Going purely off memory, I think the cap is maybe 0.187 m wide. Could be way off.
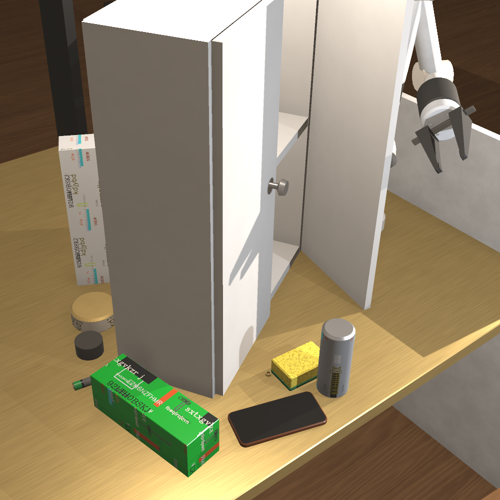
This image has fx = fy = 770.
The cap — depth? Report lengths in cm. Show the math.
Actual size ~ 4.8 cm
Edge pixels: (75, 347), (103, 343)
Size in the image = sqrt((103 - 75)**2 + (347 - 343)**2) = 28 px
Depth = focal length * actual size / size in the image = 770 * 4.8 / 28 = 132.0 cm
